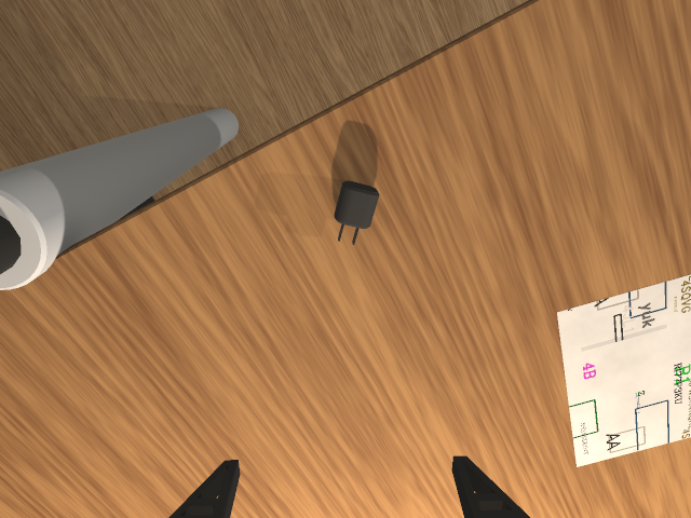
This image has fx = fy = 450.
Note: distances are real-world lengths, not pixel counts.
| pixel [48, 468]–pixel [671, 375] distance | 65.7 centimeters |
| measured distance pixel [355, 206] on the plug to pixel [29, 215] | 25.4 centimeters |
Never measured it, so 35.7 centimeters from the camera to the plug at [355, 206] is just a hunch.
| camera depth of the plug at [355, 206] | 35.4 centimeters |
